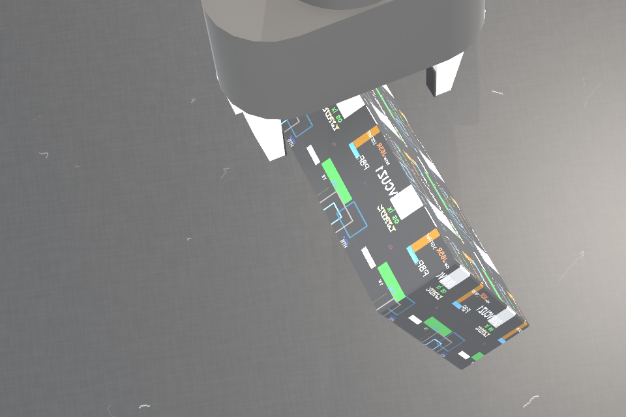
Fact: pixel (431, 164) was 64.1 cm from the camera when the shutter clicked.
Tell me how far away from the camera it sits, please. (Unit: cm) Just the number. 64.1
